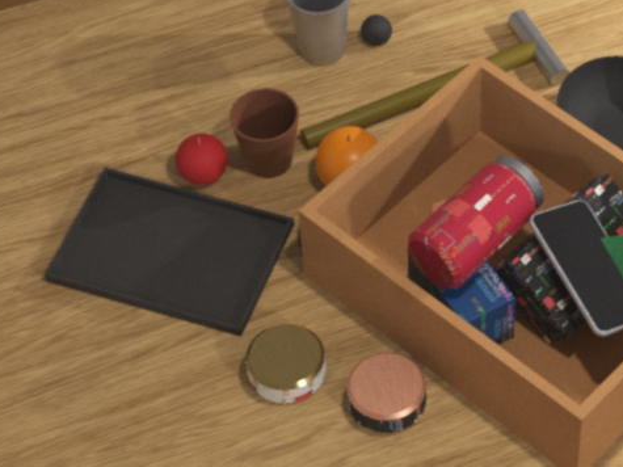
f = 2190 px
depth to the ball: 2.67 m
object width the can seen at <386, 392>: 0.08 m
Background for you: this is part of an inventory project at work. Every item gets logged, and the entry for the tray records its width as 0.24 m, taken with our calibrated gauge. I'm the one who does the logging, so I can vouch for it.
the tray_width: 0.24 m
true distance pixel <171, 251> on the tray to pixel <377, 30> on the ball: 0.39 m
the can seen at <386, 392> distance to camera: 2.36 m
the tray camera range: 2.52 m
